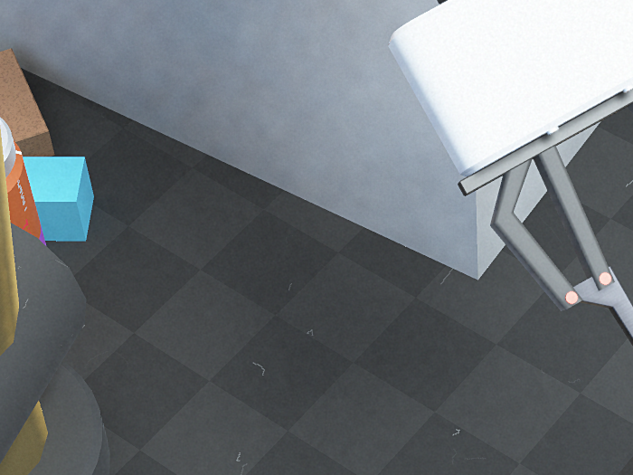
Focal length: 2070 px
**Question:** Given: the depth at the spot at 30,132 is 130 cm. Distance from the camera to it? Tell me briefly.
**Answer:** 130 cm from the camera.

